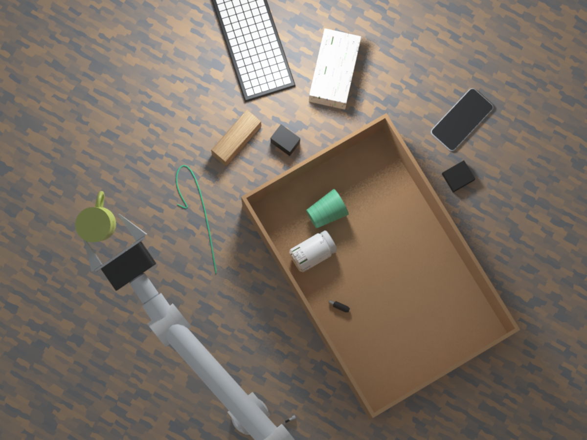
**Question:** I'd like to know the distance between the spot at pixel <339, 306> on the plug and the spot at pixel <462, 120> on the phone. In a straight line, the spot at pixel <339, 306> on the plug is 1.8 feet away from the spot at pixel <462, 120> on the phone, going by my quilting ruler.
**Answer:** 1.8 feet

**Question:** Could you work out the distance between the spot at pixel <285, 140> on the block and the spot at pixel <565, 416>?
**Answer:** 3.1 feet

